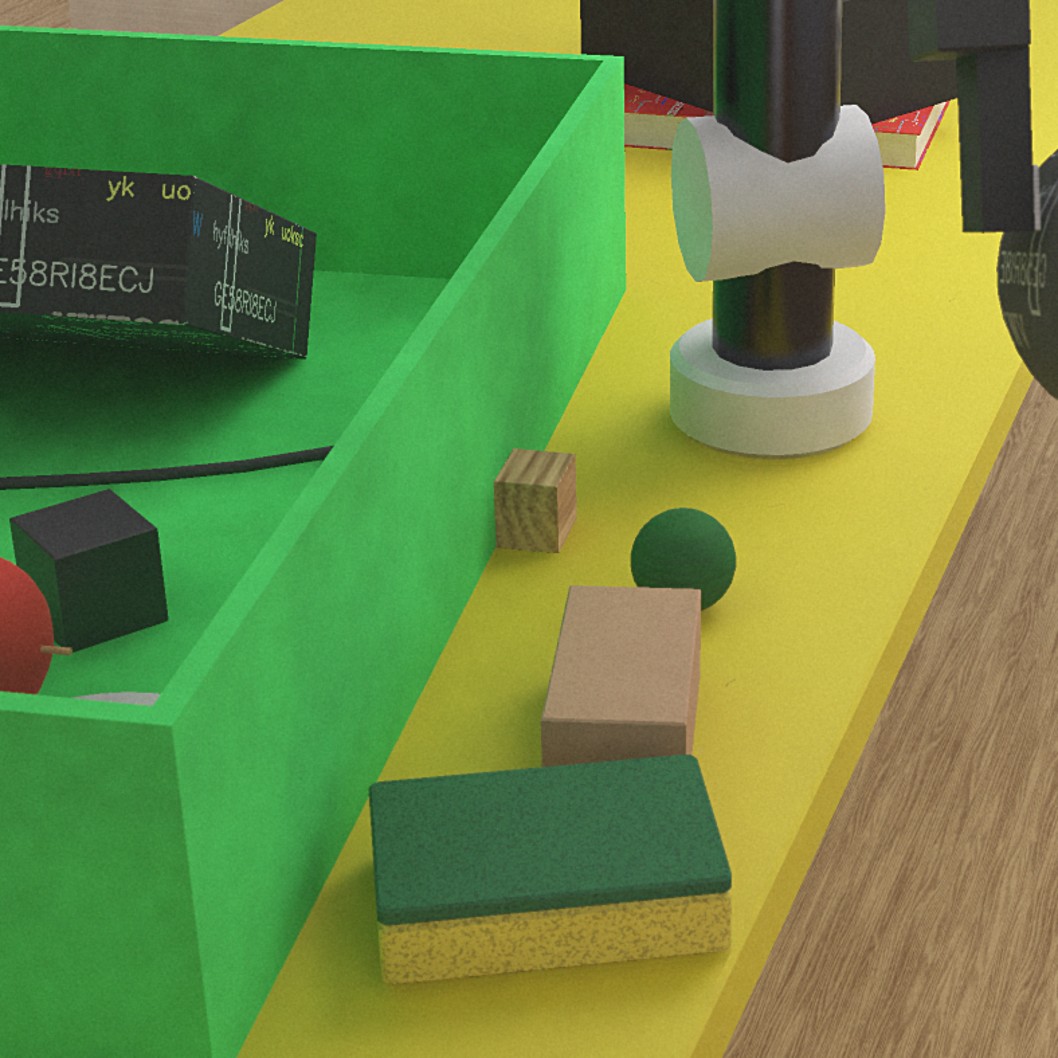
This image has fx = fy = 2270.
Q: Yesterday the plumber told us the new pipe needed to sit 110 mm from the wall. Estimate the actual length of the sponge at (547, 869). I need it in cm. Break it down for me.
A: Depth ~ 66.6 cm
Edges: (374, 884), (725, 853)
Size in pixels = sqrt((725 - 374)**2 + (884 - 853)**2) = 352 px
Actual size = depth * size in pixels / focal length = 66.6 * 352 / 2270 = 10.3 cm
